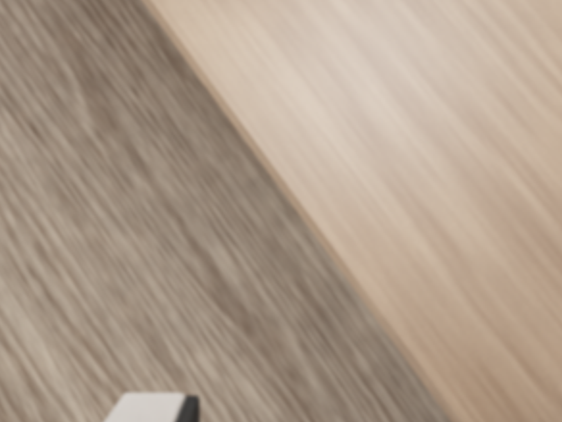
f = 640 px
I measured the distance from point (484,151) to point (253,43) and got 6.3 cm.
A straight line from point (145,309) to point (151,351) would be 5.8 cm long.
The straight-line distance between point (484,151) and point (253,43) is 6.3 cm.
